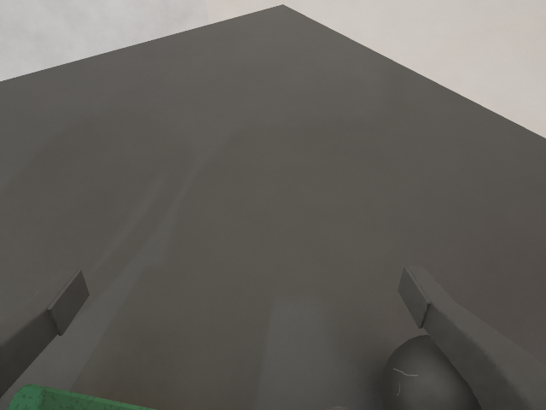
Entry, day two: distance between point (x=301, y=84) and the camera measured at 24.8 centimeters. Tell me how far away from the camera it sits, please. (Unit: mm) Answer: 248
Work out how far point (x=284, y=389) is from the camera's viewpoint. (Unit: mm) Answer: 116
